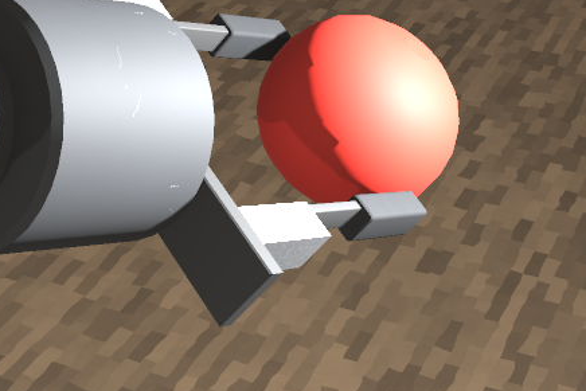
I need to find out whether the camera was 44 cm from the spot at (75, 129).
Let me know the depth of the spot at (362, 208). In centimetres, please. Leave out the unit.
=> 43.8
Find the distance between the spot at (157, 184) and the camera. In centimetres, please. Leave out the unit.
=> 35.3
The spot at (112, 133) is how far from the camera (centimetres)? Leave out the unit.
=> 33.1
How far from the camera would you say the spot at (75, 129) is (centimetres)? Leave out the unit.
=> 31.9
